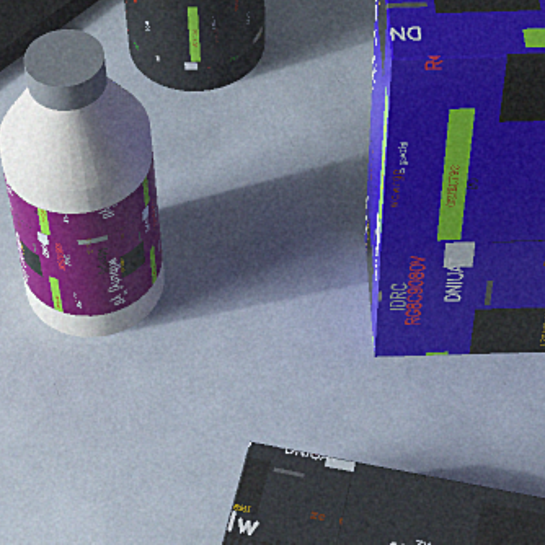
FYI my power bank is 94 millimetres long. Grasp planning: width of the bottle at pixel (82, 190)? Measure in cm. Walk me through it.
Depth: about 68.9 cm
Endpoints: (6, 192), (153, 173)
Size in the image = sqrt((153 - 6)^2 + (192 - 173)^2) = 148 px
Focal length: about 1770 px
Actual size = depth * size in the image / focal length = 68.9 * 148 / 1770 = 5.8 cm
